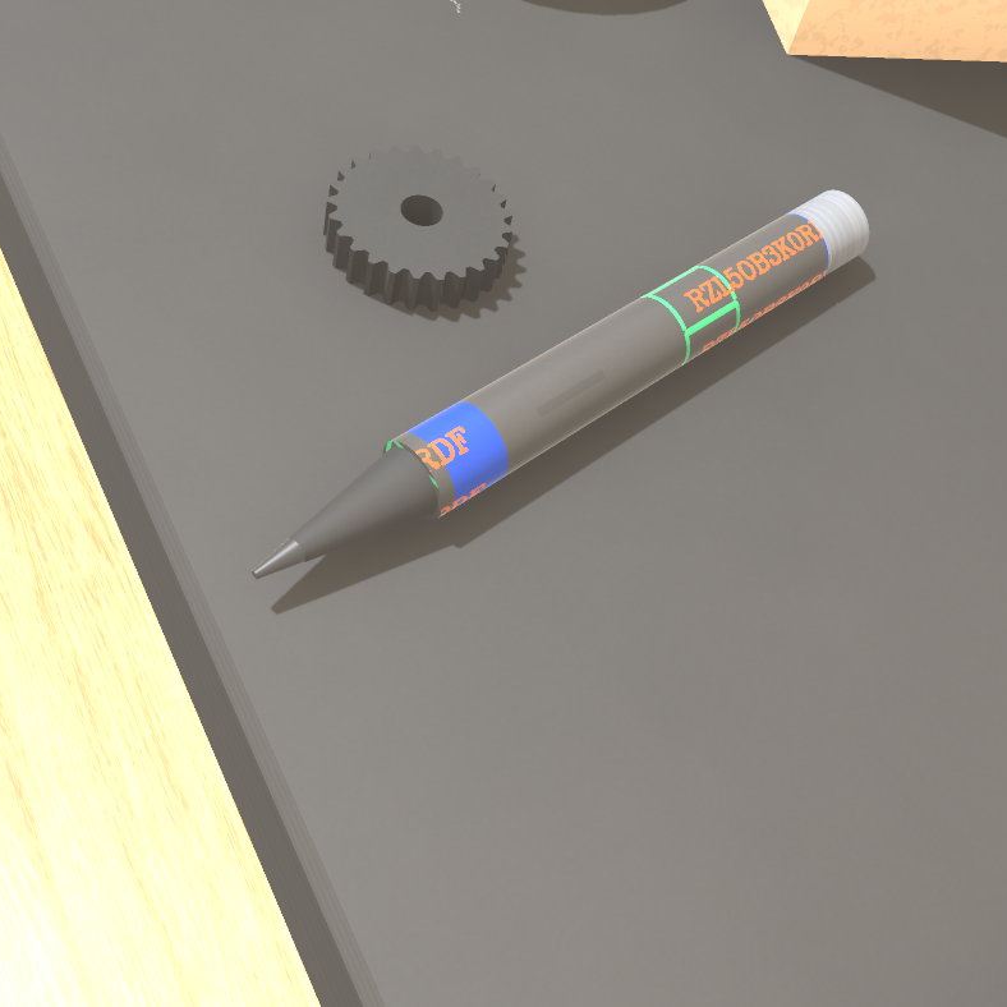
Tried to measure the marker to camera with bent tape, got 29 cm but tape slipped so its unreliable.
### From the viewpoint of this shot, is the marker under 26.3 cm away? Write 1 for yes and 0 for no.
1

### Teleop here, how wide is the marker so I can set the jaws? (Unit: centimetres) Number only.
1.3

